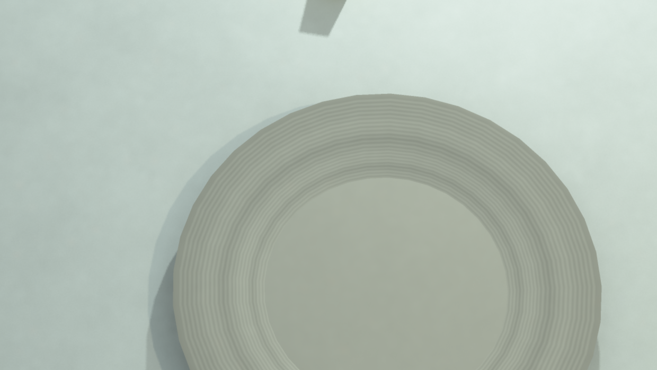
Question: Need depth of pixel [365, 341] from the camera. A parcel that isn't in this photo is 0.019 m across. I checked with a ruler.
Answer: It's roughly 0.71 m from the lens.

